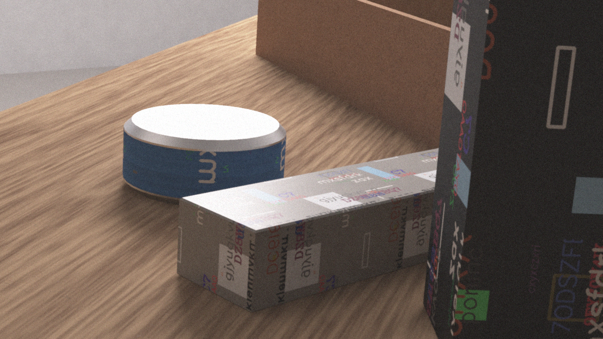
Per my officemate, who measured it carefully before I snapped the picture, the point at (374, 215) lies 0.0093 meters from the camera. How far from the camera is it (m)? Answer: Roughly 0.473 meters. The 0.0093 meters figure must have the wrong number or unit.
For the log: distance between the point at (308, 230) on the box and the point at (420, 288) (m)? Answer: 0.06 meters
